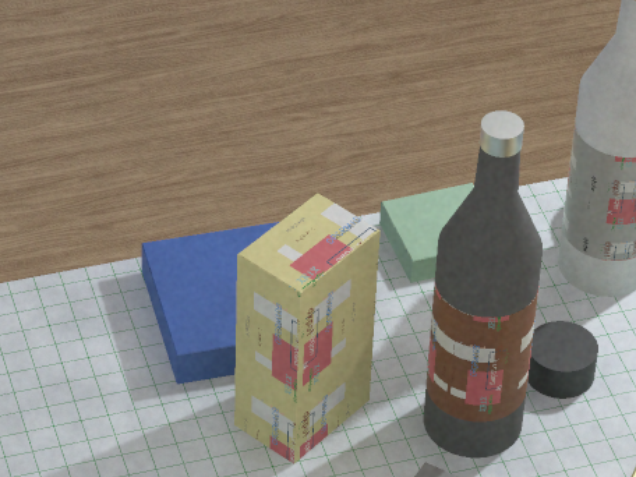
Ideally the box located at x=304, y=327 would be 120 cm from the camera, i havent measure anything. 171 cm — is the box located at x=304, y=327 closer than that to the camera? nope
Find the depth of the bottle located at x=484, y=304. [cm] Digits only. 201
